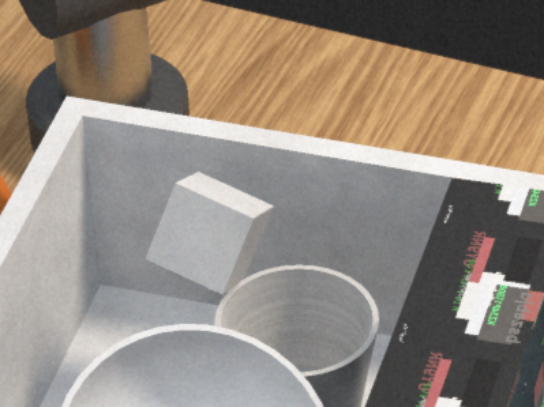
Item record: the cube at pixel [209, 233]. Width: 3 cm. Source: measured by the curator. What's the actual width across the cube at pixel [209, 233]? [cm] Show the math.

Actual span ≈ 3.0 cm, as given
So the width is 3.0 cm.
